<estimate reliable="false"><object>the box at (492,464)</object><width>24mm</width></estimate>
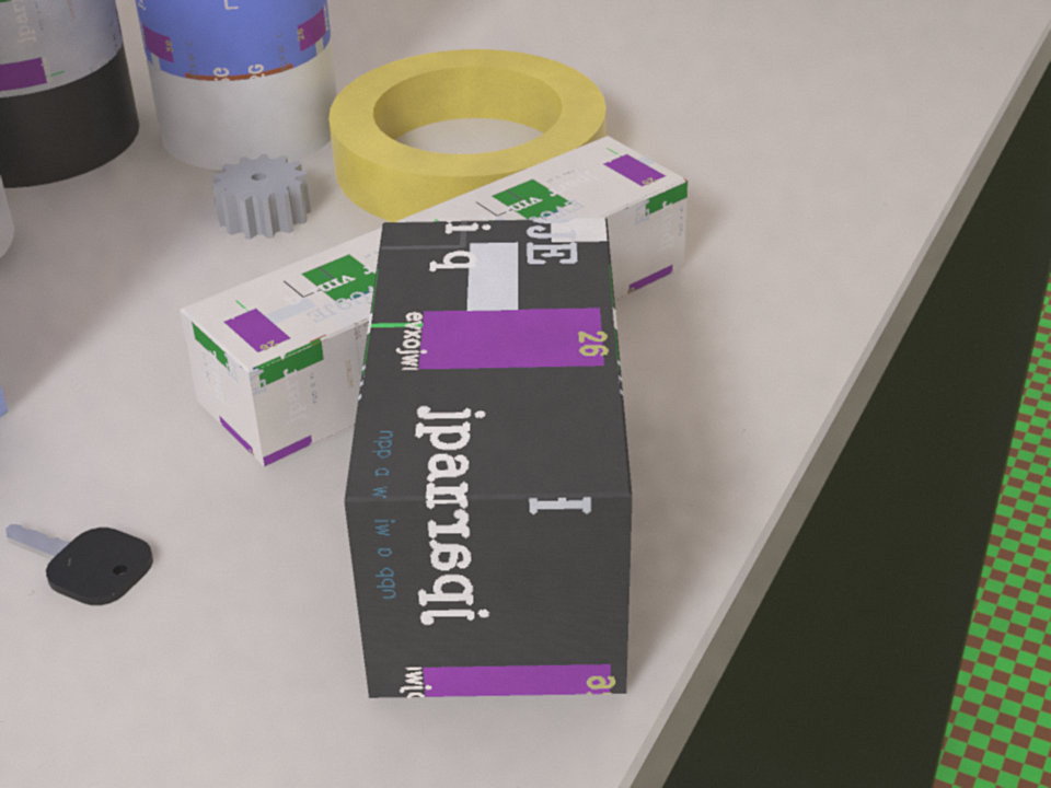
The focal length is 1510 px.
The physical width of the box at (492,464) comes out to 66mm.
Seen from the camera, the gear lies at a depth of 565mm.
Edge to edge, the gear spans 36mm.
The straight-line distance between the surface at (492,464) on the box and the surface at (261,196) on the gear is 244mm.
